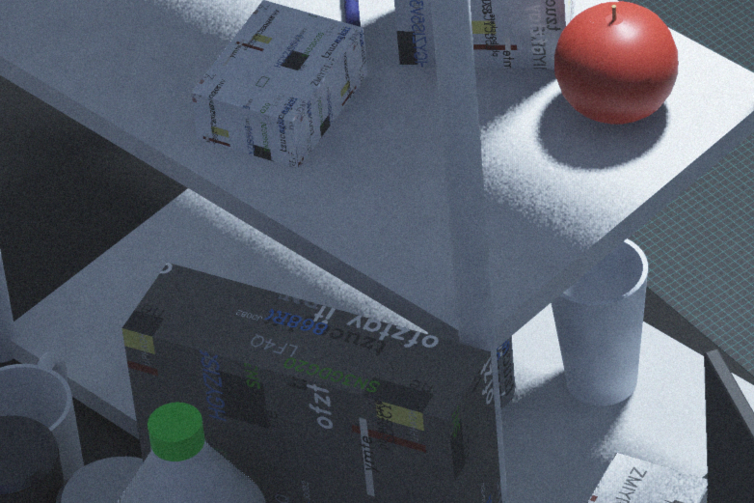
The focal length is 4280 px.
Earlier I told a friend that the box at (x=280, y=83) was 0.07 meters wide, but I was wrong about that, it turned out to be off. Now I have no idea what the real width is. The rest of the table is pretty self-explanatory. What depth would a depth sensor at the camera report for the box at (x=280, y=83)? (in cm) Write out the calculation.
Real span ≈ 7.8 cm
Edges: (227, 44), (332, 121)
Span in pixels = √((332 − 227)² + (121 − 44)²) = 130 px
Distance from the camera = focal length × real span / span in pixels = 4280 × 7.8 / 130 = 256.8 cm
